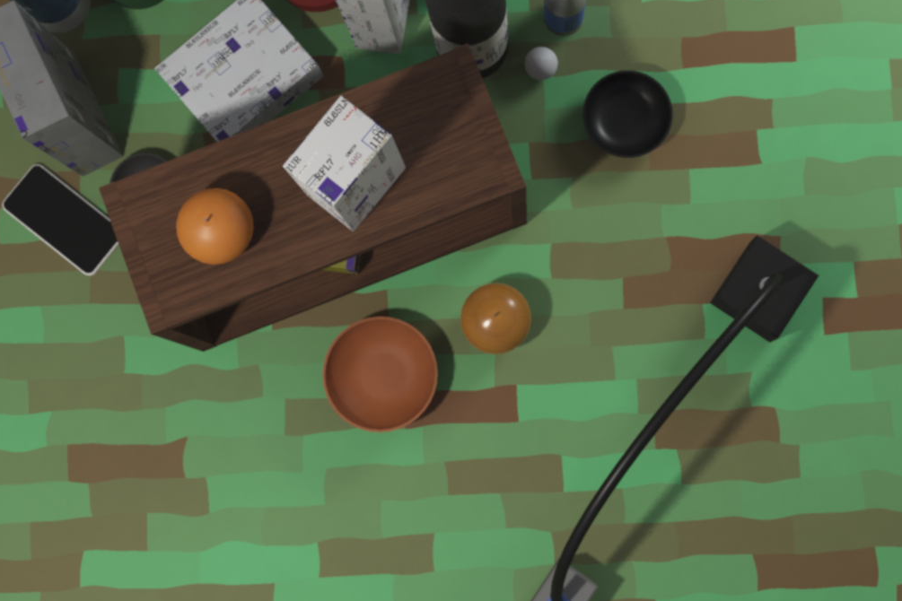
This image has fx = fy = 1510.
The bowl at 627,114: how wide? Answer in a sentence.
The span of the bowl at 627,114 from edge to edge is 11 cm.
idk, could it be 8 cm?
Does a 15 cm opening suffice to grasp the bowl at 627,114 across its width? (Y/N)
Y
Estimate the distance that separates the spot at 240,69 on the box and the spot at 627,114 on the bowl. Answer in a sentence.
The spot at 240,69 on the box and the spot at 627,114 on the bowl are 47 cm apart.
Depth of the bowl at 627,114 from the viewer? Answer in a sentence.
Along the camera's viewing axis, the bowl at 627,114 is 182 cm out.
